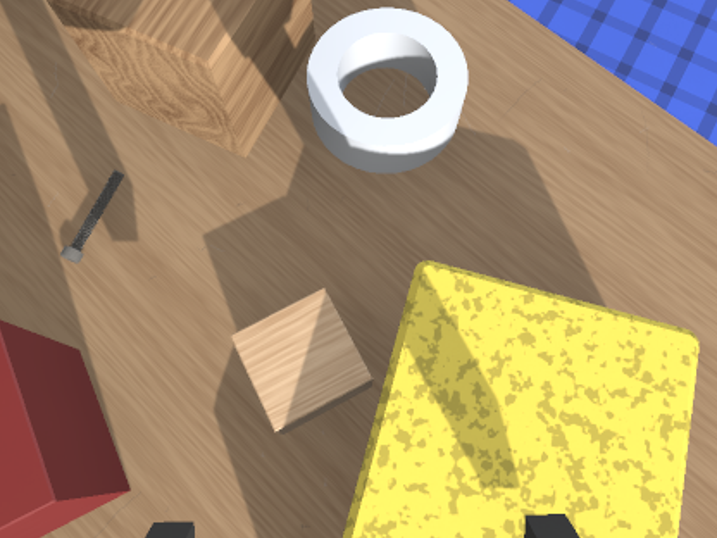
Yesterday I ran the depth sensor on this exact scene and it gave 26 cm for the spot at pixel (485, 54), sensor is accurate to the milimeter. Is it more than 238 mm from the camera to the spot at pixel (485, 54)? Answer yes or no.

Yes.

